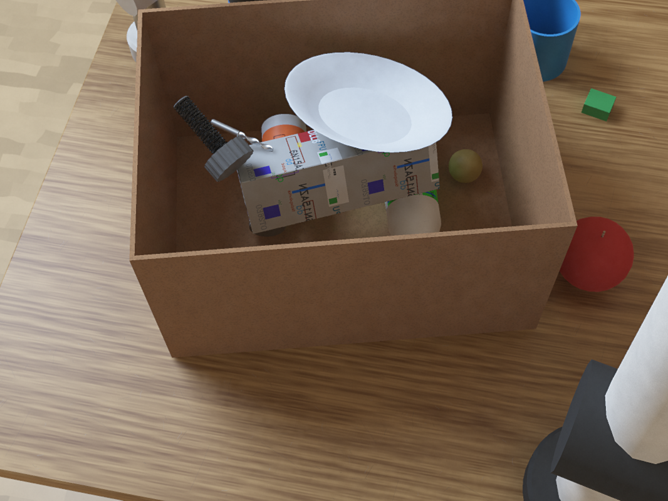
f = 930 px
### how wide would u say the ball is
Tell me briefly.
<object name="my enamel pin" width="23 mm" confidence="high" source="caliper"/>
Close to 38 mm.

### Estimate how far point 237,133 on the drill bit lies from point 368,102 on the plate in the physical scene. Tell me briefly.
roughly 141 mm

